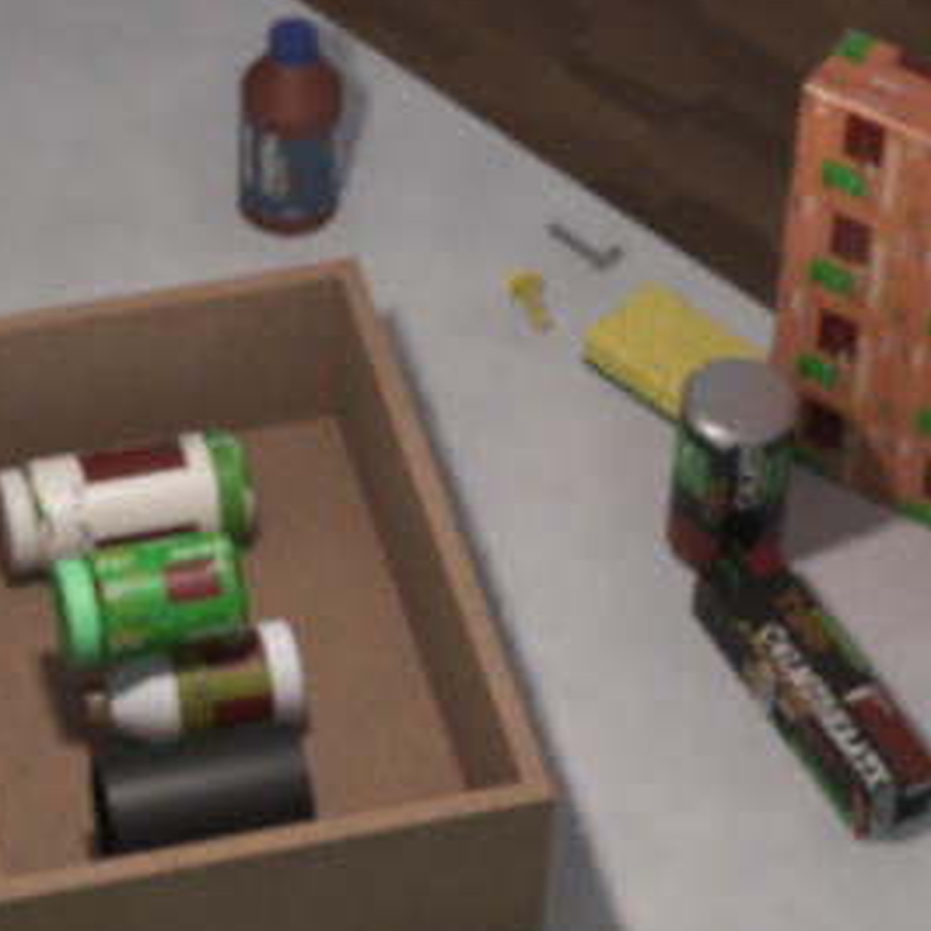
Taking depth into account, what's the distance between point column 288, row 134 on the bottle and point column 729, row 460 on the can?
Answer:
0.36 m
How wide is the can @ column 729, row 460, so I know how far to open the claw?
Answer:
0.06 m
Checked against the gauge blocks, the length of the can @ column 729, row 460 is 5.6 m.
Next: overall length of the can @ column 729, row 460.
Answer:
5.6 m can't be right. It looks like about 0.12 m.
